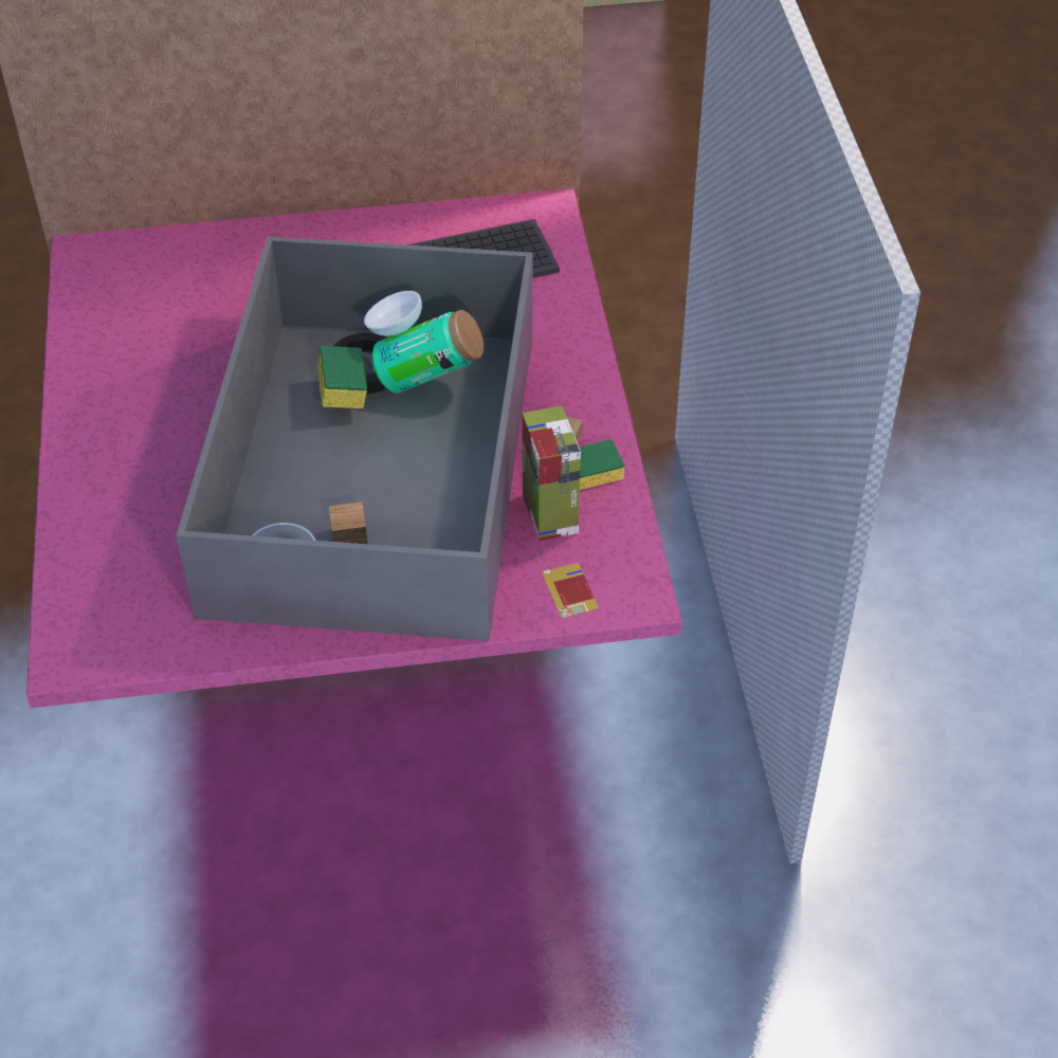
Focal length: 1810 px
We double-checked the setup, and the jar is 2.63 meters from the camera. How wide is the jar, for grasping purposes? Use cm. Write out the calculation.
Distance from the camera = 263.0 cm (from the question)
Opposite edges: (417, 326), (437, 376)
Span in pixels = √((437 - 417)² + (376 - 326)²) = 54 px
Physical span = distance from the camera × span in pixels / focal length = 263.0 × 54 / 1810 = 7.8 cm
